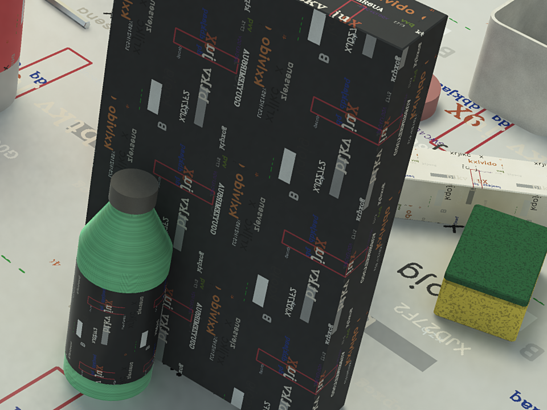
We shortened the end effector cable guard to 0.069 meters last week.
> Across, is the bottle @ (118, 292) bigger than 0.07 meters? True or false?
false
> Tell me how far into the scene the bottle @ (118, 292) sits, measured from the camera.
approximately 1.06 meters
